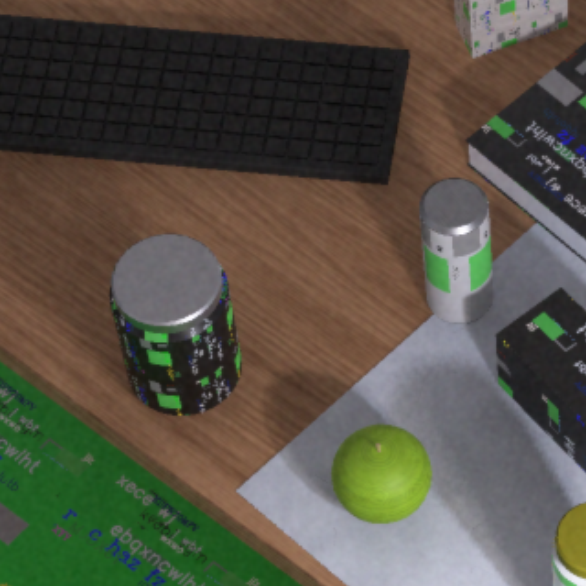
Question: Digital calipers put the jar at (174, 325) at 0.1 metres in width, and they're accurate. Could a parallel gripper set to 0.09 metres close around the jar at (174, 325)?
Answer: no

